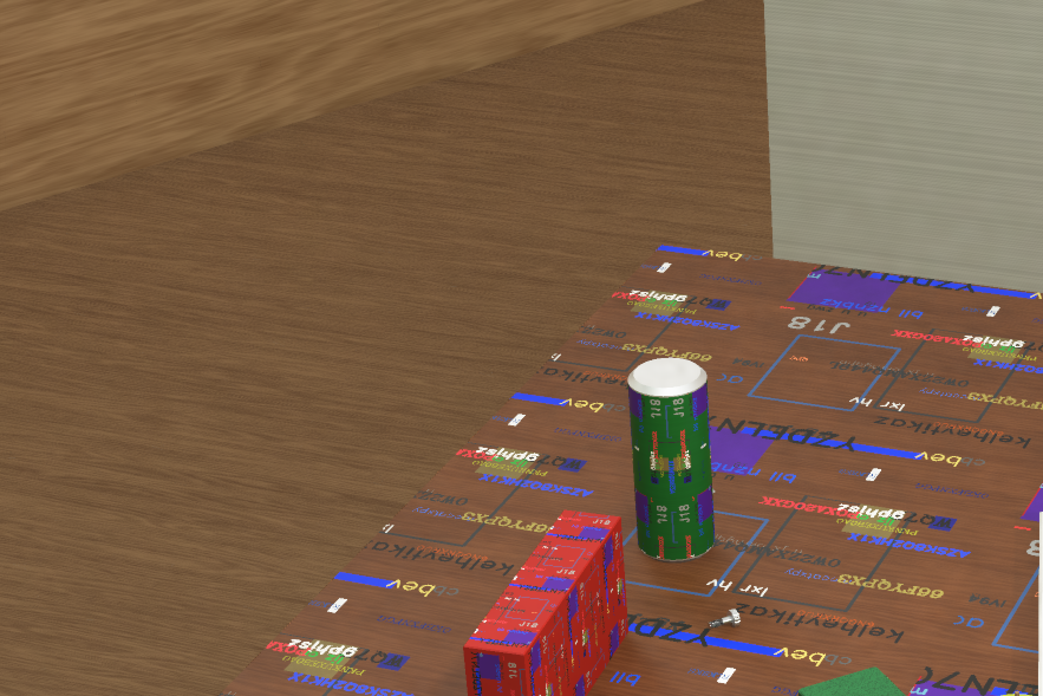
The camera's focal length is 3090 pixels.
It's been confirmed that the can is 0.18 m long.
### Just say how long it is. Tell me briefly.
0.18 m, as you mentioned.

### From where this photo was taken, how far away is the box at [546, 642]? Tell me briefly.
The depth is 2.39 m.

